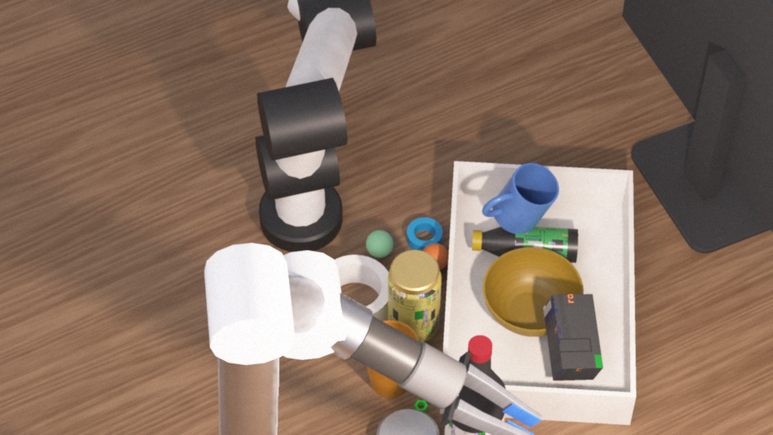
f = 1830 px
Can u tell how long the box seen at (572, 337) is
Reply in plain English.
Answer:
0.12 meters or so.
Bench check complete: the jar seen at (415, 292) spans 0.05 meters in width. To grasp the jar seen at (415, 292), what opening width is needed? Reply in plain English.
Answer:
0.05 meters
